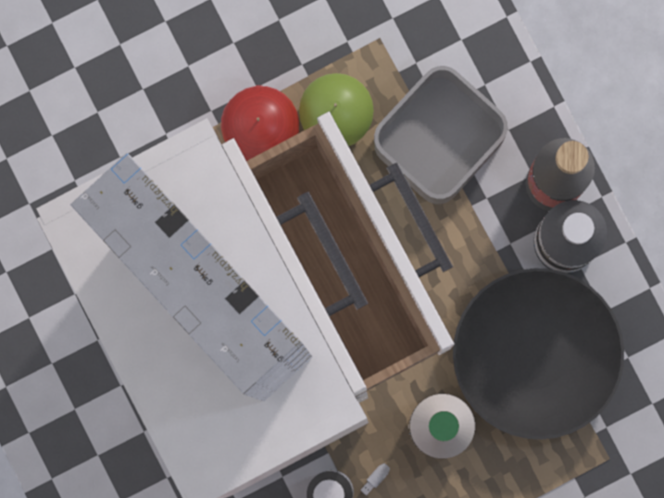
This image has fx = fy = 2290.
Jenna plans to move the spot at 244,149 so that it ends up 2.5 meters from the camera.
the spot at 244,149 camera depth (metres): 2.37
